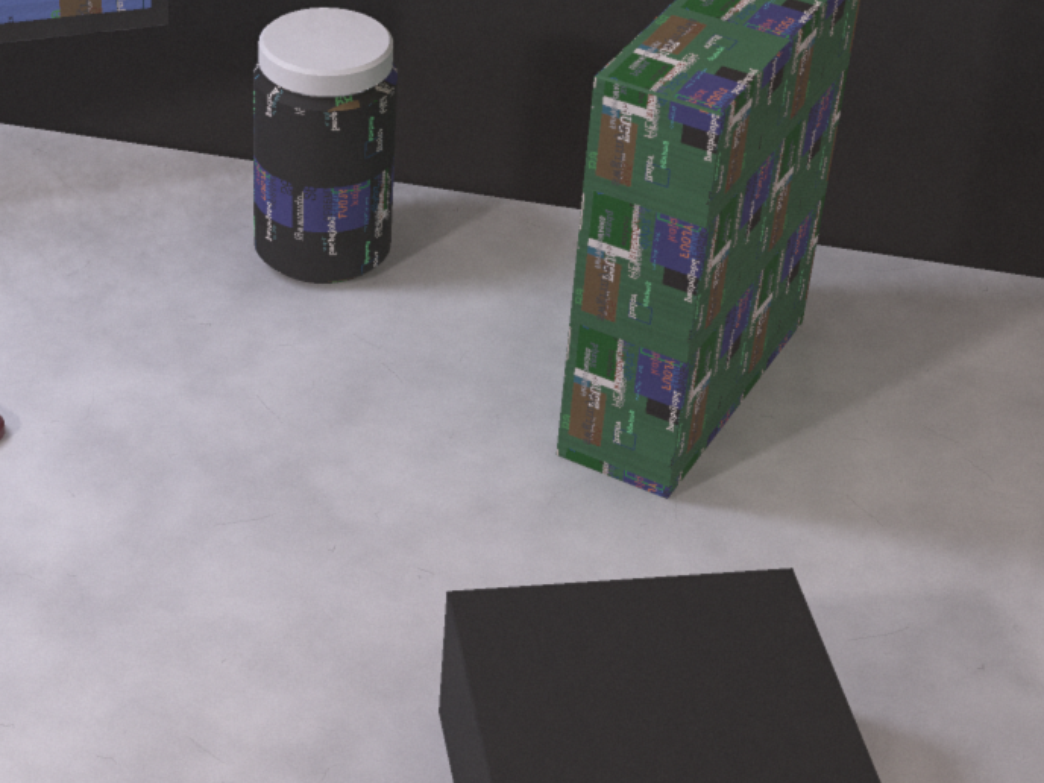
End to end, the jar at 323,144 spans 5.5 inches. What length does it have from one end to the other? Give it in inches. Using the given value, 5.5 inches.
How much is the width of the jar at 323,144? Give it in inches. 2.7 inches wide.
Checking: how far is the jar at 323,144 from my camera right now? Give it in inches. The camera is 42.8 inches from the jar at 323,144.
